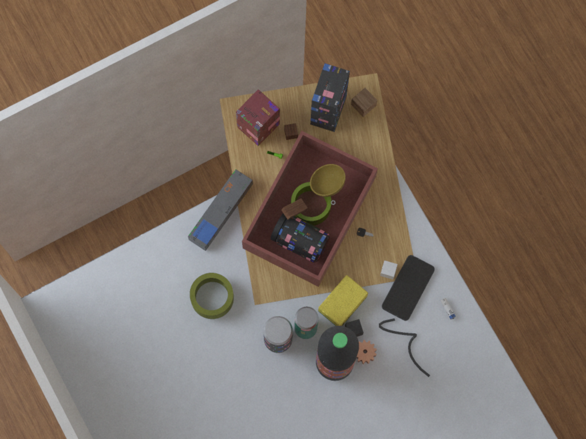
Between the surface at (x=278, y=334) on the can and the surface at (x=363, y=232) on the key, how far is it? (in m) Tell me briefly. About 0.35 m.
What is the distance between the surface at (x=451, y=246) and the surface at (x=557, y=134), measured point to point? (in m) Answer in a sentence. My estimate is 0.48 m.
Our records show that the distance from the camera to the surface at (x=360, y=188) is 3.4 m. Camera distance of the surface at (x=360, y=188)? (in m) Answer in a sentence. That's 3.4 m.
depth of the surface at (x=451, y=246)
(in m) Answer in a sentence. The camera is 4.2 m from the surface at (x=451, y=246).
